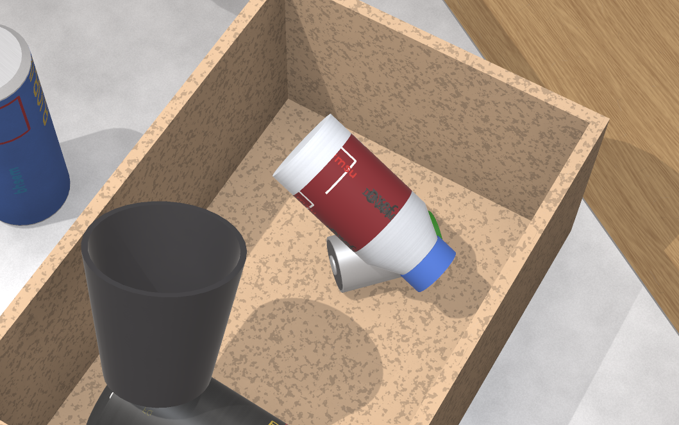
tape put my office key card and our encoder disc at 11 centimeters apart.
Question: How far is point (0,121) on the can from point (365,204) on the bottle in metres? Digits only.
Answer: 0.195

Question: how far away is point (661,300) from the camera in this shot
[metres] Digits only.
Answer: 1.57

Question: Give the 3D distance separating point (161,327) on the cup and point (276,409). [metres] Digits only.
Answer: 0.154

